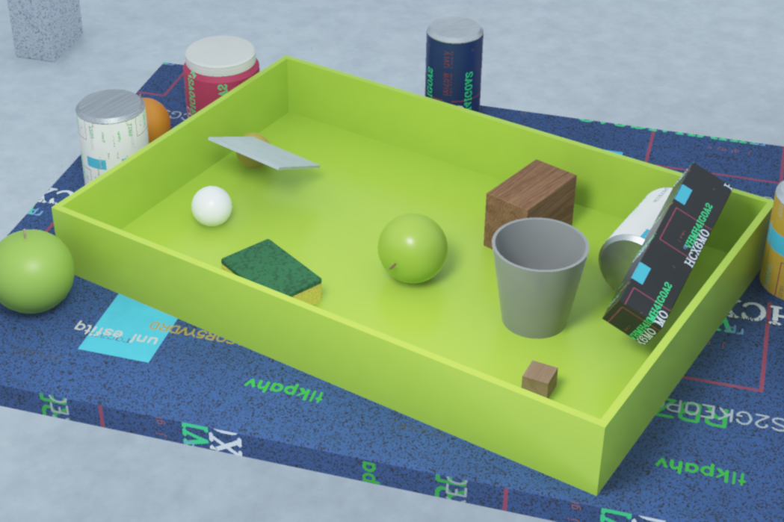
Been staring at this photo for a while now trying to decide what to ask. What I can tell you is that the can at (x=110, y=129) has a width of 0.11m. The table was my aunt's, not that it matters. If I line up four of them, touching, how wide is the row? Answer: 0.44m
